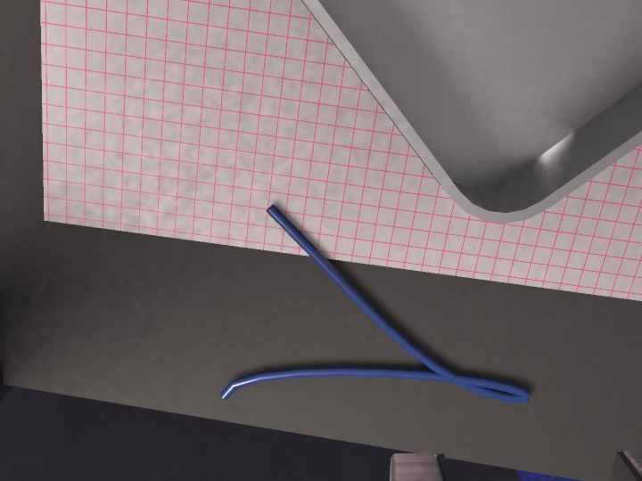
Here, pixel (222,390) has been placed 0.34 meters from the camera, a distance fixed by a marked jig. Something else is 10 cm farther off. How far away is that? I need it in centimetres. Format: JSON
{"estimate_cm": 44}

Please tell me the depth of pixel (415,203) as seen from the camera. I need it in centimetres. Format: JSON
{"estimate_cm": 29.9}

